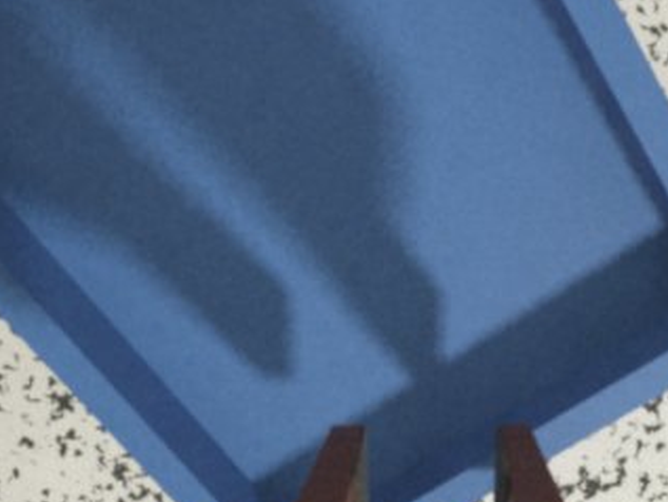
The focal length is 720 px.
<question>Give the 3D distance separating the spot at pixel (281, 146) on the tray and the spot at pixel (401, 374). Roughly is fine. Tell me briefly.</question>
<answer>The distance is about 5 cm.</answer>
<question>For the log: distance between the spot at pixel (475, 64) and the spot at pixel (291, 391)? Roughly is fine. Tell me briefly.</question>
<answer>Around 7 cm, point to point.</answer>
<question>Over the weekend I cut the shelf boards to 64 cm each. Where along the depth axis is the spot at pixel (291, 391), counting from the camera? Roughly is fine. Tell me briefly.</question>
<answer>I'd say 14 cm.</answer>
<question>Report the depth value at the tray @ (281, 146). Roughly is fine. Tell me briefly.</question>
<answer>13 cm.</answer>
